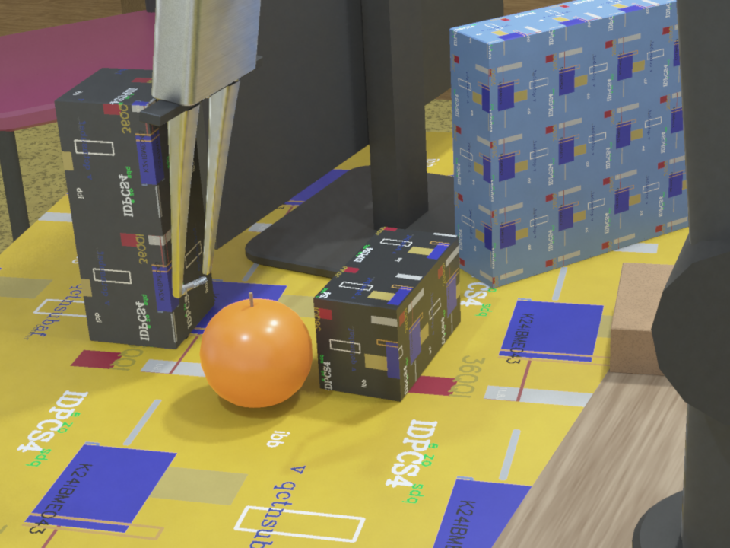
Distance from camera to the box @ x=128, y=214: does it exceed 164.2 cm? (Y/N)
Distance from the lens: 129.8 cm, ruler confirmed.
N
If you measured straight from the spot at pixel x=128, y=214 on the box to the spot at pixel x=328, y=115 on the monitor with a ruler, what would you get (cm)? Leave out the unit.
23.3
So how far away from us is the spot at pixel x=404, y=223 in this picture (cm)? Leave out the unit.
153
